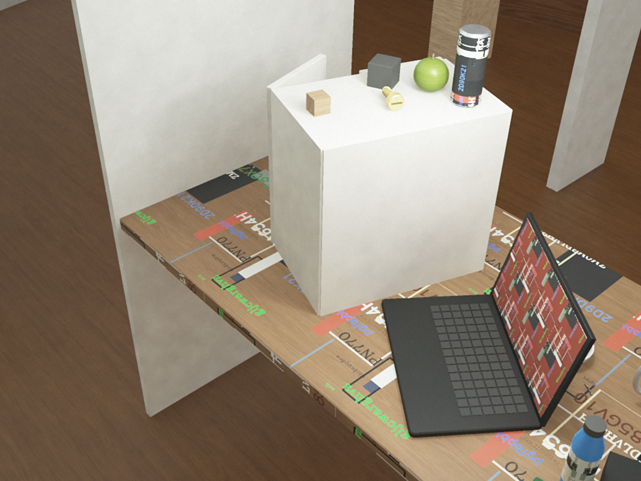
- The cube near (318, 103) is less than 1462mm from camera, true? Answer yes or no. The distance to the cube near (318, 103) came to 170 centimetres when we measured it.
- no
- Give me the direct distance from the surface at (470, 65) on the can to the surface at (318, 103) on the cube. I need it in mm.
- 343mm
